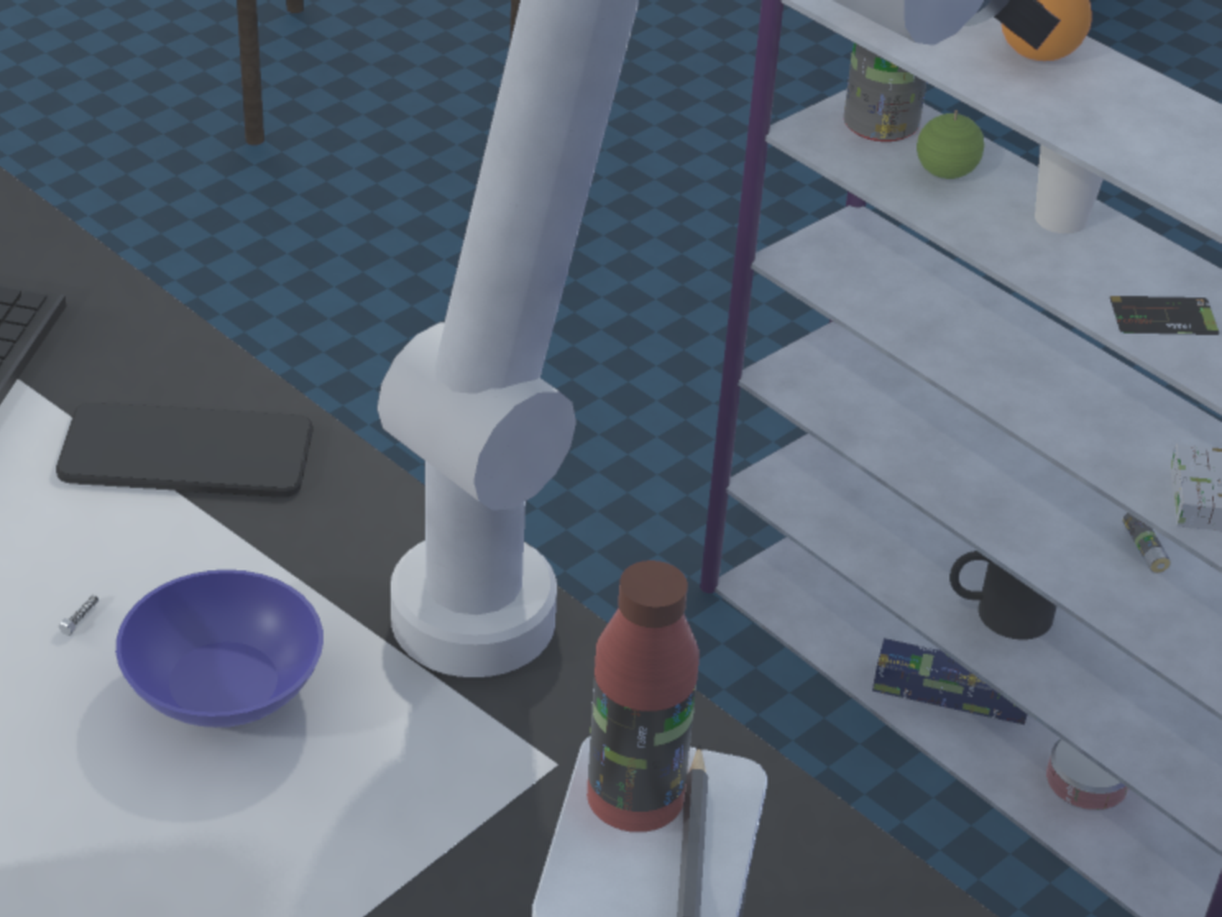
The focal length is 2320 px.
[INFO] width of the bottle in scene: 4.5 centimetres.
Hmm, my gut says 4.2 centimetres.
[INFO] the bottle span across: 4.5 centimetres.
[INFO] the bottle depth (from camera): 104.6 centimetres.
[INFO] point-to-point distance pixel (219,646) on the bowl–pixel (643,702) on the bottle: 40.2 centimetres.
